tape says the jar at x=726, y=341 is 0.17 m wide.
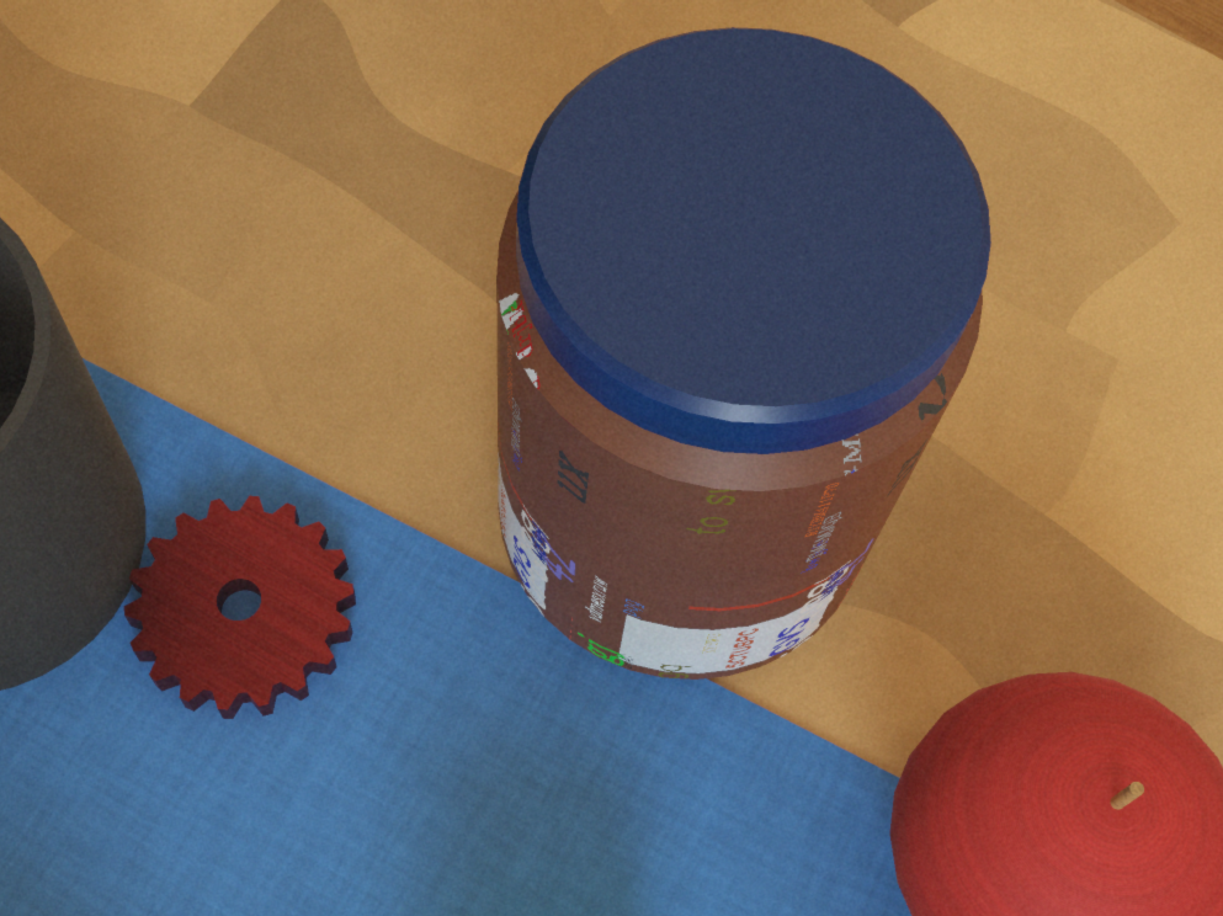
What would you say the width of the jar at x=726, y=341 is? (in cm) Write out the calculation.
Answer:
Physical span = 17.0 cm, as given
There's nothing to calculate: the width is 17.0 cm.
